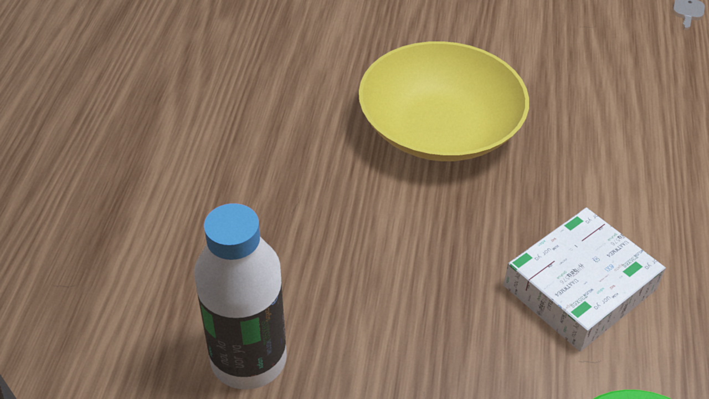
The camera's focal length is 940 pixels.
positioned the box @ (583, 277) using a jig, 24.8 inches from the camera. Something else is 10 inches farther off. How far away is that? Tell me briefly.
Going by the figure you gave, it's 34.8 inches.

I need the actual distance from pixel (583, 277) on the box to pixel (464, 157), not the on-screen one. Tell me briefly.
5.2 inches

